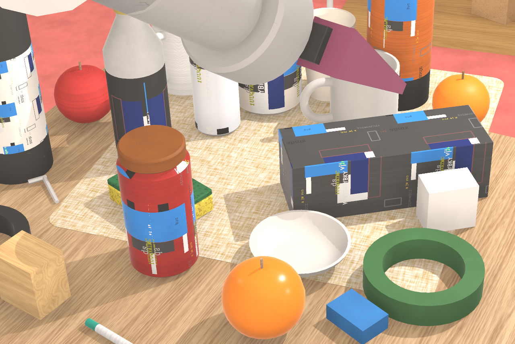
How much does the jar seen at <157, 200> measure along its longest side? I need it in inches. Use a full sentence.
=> The span of the jar seen at <157, 200> along its longest direction is 5.7 inches.
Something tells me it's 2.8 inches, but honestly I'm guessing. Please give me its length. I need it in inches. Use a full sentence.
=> The span of the jar seen at <157, 200> along its longest direction is 5.7 inches.
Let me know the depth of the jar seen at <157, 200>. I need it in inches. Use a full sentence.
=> Seen from the camera, the jar seen at <157, 200> lies at a depth of 36.5 inches.
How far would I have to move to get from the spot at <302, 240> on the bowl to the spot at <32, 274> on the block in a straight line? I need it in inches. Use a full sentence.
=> A straight line from the spot at <302, 240> on the bowl to the spot at <32, 274> on the block would be 10.5 inches long.
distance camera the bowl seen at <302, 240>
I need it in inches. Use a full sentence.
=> The bowl seen at <302, 240> sits 40.1 inches from the camera.
